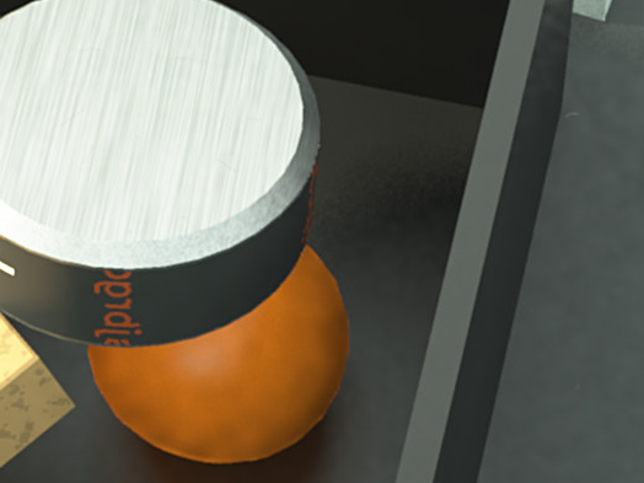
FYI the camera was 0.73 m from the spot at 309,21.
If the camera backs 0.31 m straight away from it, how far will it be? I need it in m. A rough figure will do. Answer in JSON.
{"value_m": 1.04}
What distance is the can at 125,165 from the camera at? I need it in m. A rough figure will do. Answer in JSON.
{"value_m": 0.56}
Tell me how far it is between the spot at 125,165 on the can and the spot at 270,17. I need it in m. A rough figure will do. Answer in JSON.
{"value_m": 0.18}
